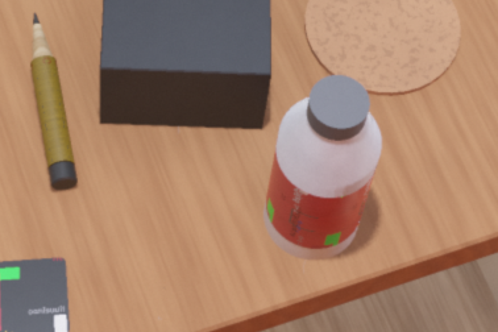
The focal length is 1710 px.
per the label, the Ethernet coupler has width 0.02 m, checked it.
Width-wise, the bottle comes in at 0.05 m.
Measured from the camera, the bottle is 0.85 m away.
